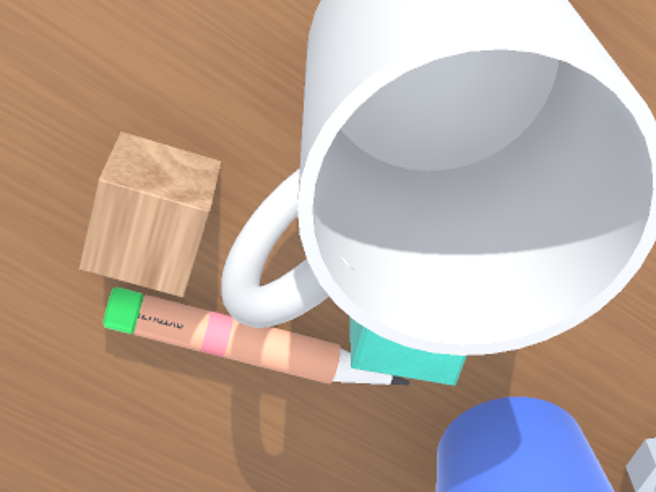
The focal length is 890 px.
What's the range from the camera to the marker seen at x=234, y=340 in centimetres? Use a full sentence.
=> The depth of the marker seen at x=234, y=340 is 28.8 centimeters.
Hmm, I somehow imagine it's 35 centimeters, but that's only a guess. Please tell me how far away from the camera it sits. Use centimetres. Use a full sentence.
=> The marker seen at x=234, y=340 has a depth from the camera of 28.8 centimeters.
